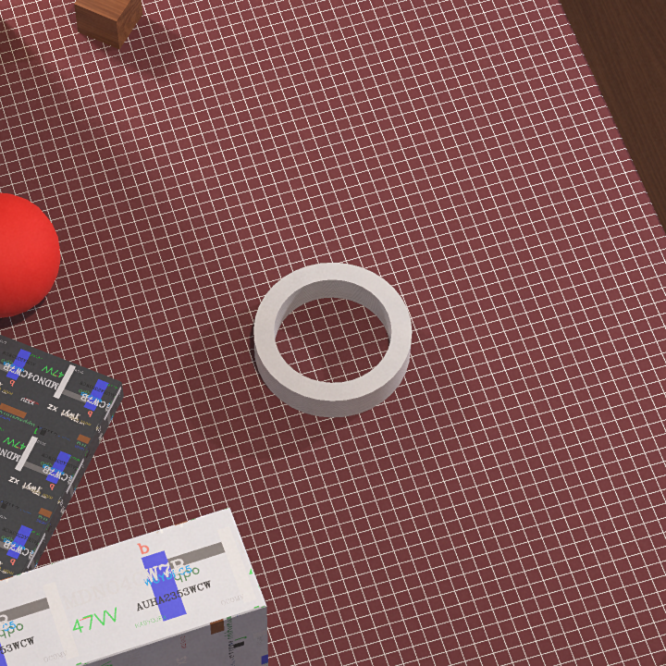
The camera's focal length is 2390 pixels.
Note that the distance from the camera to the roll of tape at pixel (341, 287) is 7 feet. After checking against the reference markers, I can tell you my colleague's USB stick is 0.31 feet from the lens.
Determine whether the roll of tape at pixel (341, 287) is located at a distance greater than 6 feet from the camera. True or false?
true
